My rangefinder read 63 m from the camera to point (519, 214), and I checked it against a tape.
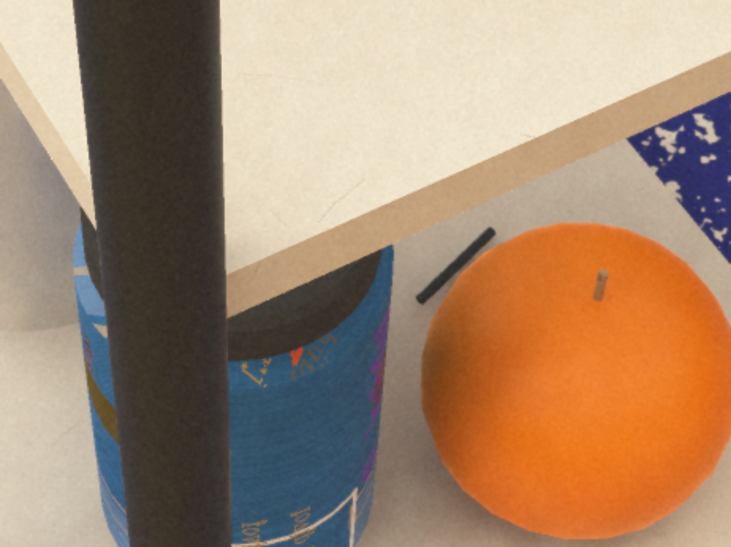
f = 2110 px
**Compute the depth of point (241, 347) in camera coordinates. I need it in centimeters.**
44.9 cm

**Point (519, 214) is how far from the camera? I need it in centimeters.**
About 62.7 cm, going by the photo. Is 63 m a typo?

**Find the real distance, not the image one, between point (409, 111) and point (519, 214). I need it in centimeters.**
32.2 cm

